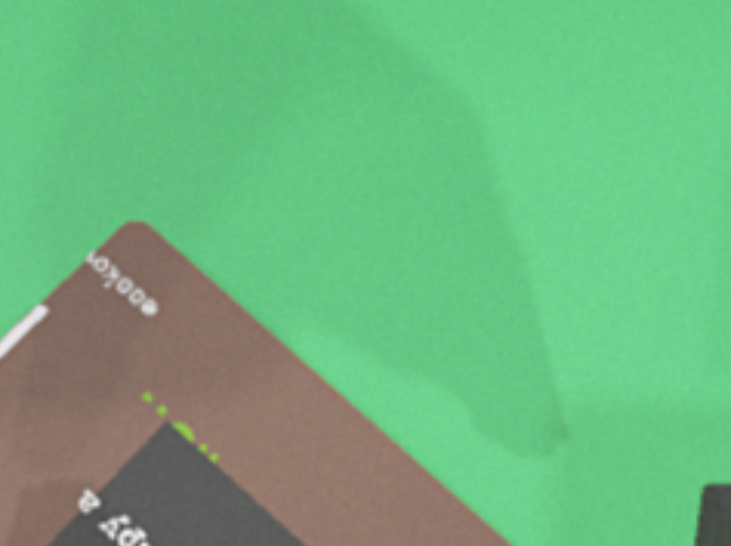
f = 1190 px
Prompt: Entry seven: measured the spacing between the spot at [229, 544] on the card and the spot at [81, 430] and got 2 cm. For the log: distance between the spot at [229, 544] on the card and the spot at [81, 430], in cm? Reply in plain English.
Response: According to the information above, 2 cm.

